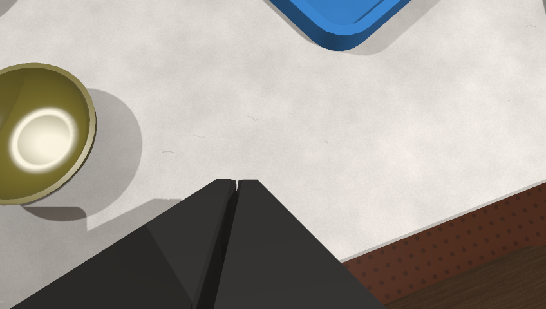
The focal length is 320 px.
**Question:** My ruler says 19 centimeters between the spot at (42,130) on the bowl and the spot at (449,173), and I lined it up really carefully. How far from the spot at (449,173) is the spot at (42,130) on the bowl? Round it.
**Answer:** The answer is 19 centimeters.

